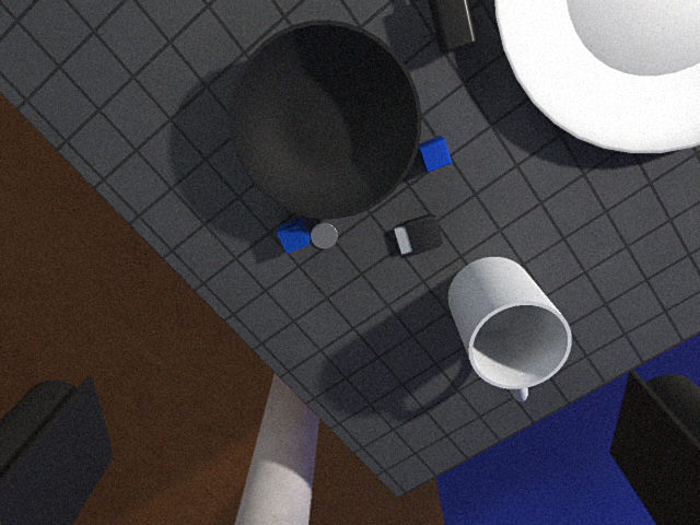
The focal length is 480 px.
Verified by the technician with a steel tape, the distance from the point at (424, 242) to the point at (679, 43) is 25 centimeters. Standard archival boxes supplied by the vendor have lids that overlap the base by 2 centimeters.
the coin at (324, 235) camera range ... 44 centimeters
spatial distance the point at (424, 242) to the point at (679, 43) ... 25 centimeters
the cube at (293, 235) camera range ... 42 centimeters
